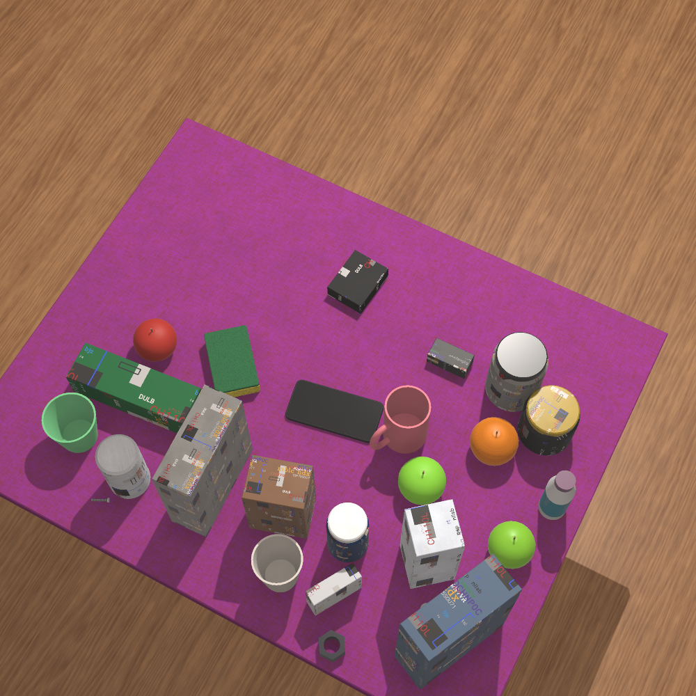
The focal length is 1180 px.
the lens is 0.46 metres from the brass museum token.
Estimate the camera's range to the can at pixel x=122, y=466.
Close to 1.77 metres.
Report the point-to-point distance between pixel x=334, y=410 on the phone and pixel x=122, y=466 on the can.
The distance is about 0.36 metres.
